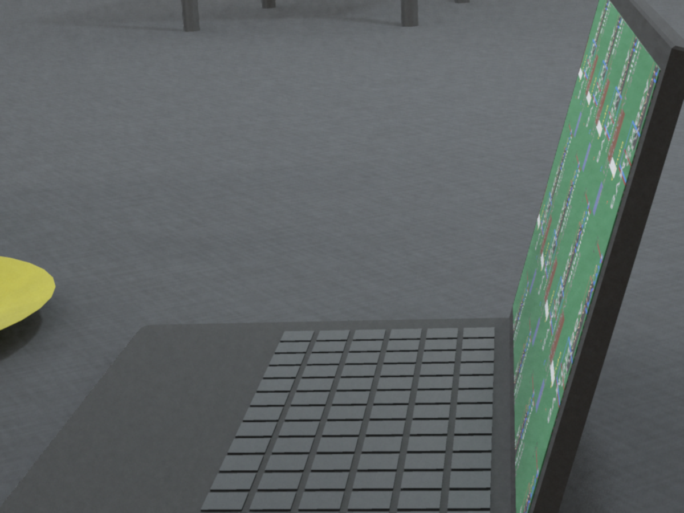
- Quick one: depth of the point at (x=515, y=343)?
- 71 centimeters.
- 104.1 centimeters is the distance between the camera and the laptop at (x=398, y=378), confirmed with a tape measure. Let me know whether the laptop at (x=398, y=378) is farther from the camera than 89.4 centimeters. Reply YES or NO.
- YES.
